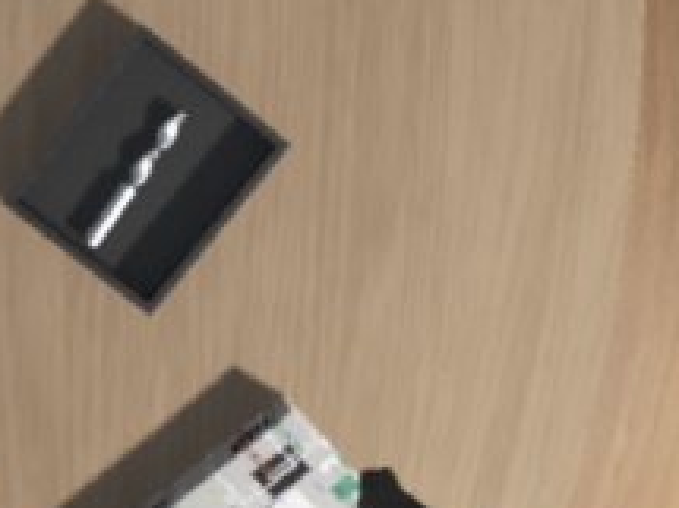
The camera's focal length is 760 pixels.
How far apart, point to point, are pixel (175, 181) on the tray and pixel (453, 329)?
~0.159 meters
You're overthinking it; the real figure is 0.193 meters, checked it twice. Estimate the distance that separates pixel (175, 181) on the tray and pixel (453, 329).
I get 0.193 meters.
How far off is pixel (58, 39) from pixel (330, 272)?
0.202 meters
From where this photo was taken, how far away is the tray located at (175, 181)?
Depth: 0.403 meters.
